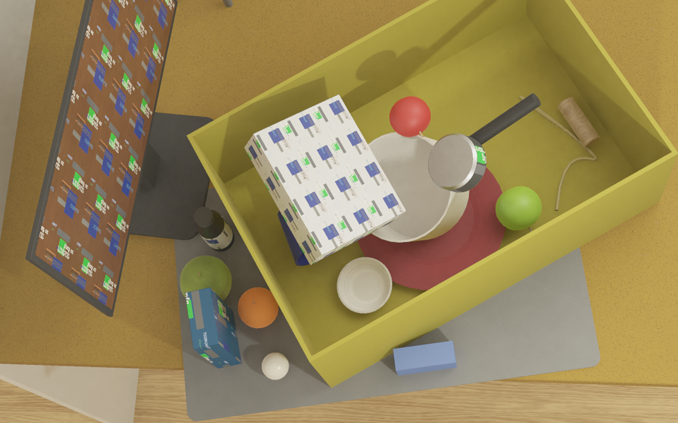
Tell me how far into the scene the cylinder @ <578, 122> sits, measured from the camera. 191 centimeters
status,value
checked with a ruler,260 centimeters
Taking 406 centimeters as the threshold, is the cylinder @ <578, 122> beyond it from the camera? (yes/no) no
